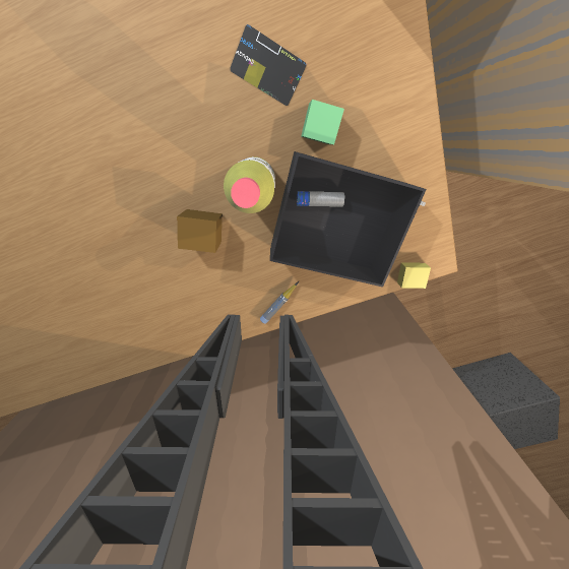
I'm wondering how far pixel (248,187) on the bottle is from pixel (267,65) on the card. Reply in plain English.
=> It comes to 7.7in.
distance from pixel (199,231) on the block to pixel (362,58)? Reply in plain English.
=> I'd say 12.3in.
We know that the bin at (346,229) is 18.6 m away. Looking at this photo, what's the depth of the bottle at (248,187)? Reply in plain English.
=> Its depth is about 12.1in.
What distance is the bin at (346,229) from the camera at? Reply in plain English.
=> Roughly 18.6in. The 18.6 m figure must have the wrong number or unit.
